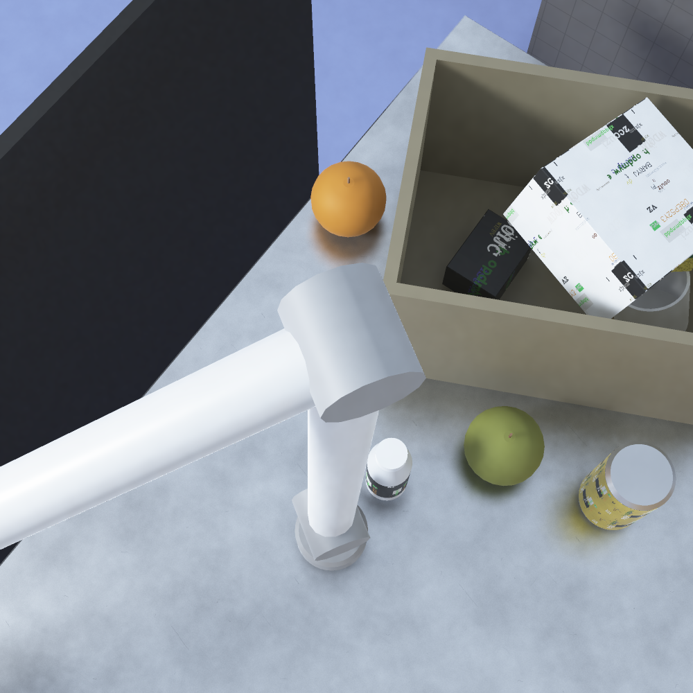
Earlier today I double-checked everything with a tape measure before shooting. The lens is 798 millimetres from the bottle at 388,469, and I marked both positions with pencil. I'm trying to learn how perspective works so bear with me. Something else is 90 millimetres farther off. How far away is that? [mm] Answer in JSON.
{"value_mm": 888}

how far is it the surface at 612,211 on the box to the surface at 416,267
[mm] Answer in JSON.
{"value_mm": 242}

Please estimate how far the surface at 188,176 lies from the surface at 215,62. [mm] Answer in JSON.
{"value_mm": 163}

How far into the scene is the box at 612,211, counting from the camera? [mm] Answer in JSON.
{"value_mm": 757}

